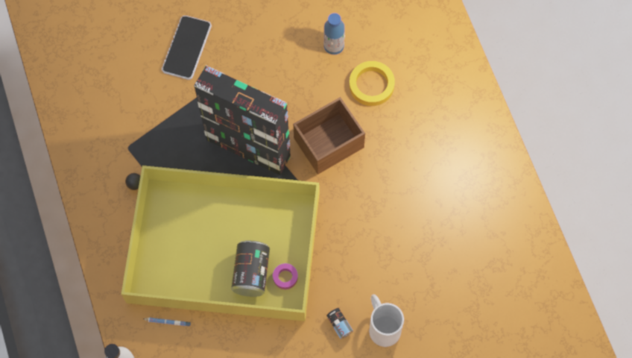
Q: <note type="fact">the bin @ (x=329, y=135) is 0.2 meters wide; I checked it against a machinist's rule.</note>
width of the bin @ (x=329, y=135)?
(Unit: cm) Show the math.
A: Physical size = 20.0 cm (your figure)
There's nothing to calculate: the width is 20.0 cm.
